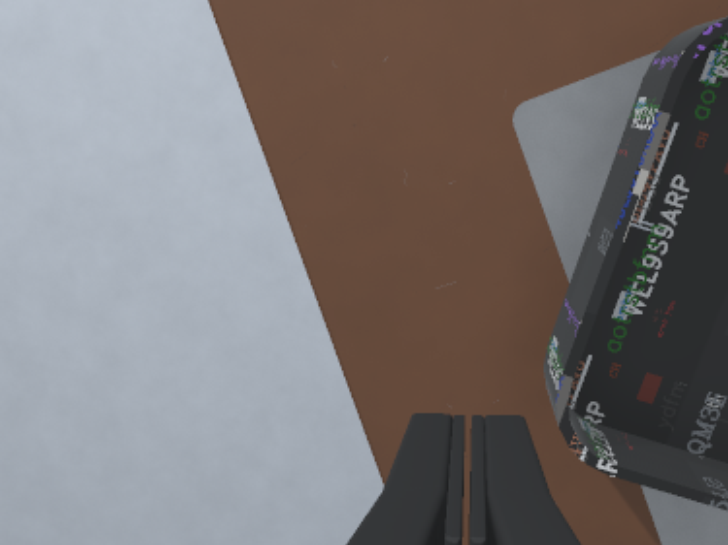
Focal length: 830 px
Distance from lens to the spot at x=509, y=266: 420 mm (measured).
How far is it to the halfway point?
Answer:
210 mm.
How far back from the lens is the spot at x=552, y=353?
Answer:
About 407 mm.
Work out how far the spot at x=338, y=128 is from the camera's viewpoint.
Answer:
About 415 mm.
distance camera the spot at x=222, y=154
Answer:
About 1367 mm.
